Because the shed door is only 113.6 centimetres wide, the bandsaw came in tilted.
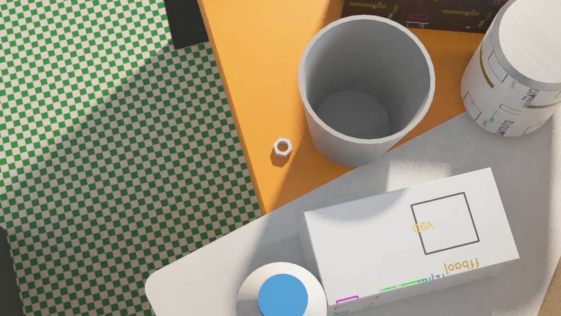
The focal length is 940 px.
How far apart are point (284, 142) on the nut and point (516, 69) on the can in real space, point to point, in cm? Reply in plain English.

In the real scene, point (284, 142) on the nut and point (516, 69) on the can are separated by 18.6 centimetres, point to point.

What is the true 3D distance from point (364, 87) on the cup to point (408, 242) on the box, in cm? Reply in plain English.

As the crow flies, point (364, 87) on the cup to point (408, 242) on the box is 14.7 centimetres.

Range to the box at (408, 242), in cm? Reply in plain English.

Along the camera's viewing axis, the box at (408, 242) is 63.4 centimetres out.

